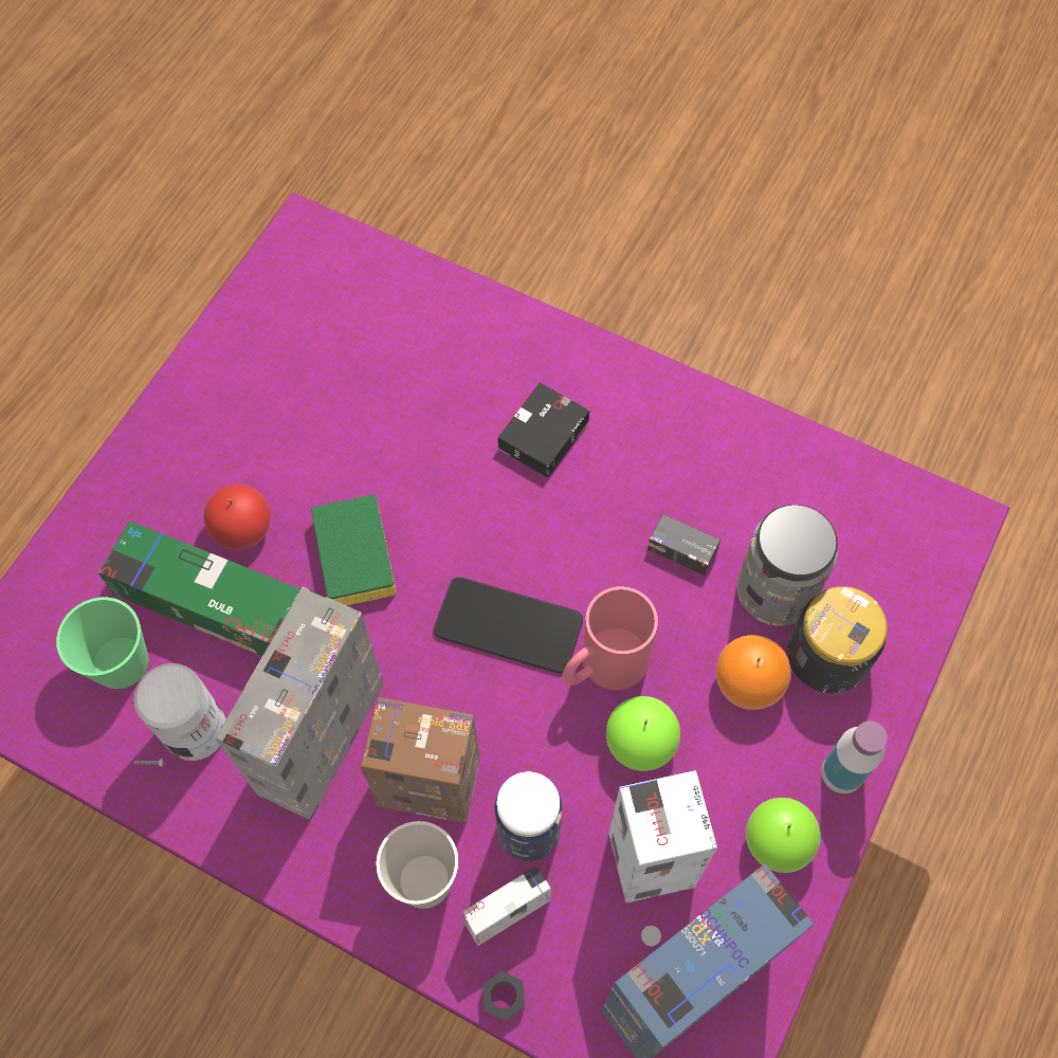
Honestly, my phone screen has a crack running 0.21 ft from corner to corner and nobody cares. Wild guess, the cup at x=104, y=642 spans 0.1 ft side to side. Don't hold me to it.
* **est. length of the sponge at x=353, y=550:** 0.4 ft
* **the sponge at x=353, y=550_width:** 0.2 ft
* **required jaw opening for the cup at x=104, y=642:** 0.3 ft
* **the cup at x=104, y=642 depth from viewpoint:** 4.8 ft
